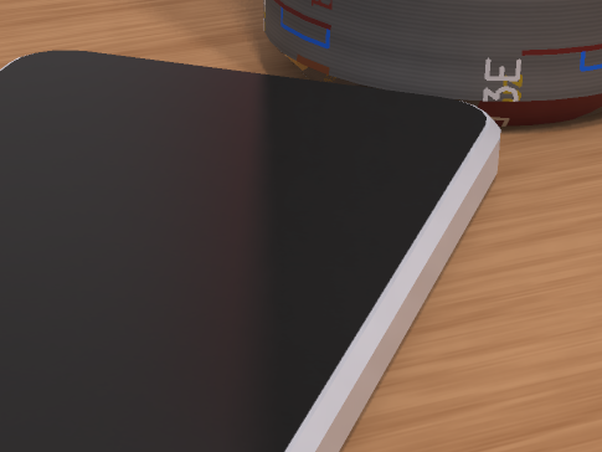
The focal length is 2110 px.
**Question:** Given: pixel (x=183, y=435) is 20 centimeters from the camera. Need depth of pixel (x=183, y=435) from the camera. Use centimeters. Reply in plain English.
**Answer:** Pixel (x=183, y=435) has a depth from the camera of 20 centimeters.

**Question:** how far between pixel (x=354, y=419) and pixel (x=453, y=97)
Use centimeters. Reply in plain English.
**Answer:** The vector from pixel (x=354, y=419) to pixel (x=453, y=97) has a length of 8.8 centimeters.

